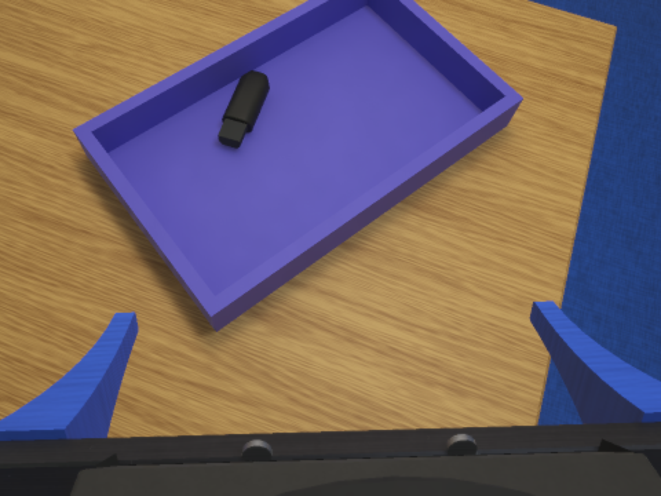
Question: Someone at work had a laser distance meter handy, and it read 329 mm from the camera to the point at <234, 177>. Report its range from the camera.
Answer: Depth: 329 mm.

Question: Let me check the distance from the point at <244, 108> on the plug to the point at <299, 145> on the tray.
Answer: It comes to 38 mm.

